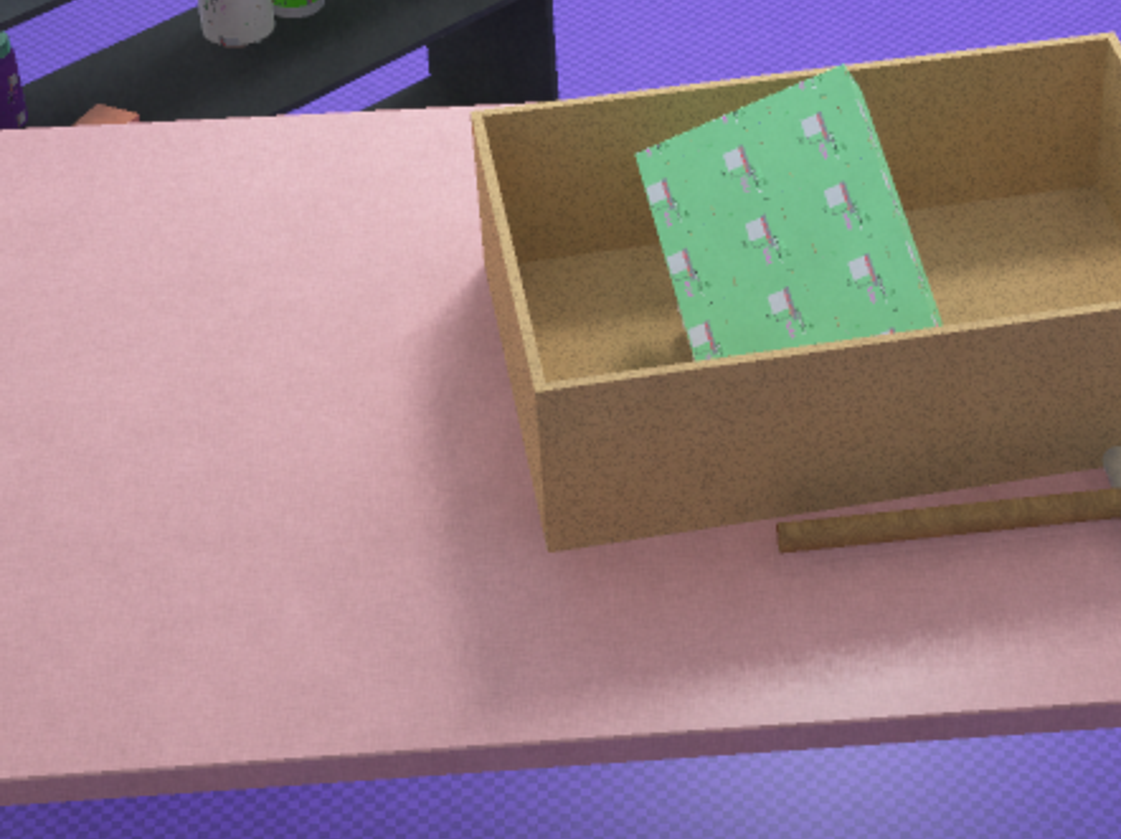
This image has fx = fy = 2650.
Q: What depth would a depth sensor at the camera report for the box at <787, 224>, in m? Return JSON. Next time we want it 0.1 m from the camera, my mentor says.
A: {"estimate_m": 2.24}
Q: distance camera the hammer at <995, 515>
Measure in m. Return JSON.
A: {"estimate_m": 2.16}
